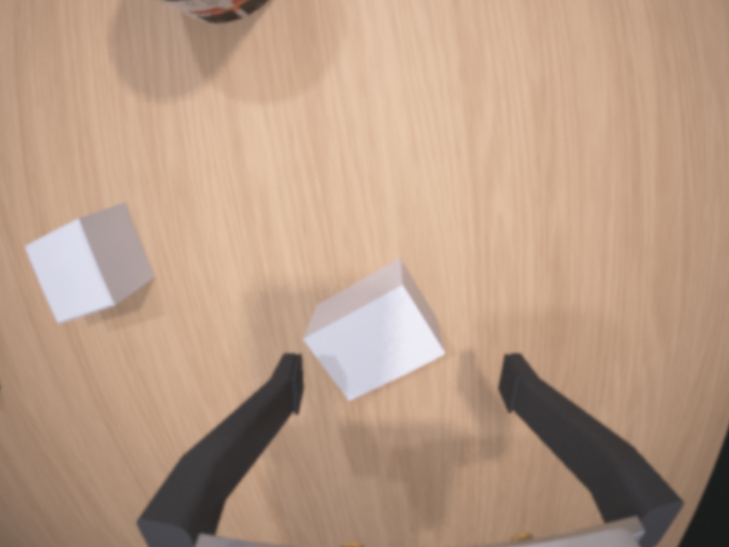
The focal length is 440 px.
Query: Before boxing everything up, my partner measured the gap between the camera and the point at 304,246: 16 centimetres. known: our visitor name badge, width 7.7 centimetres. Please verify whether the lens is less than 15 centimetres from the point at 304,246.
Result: no
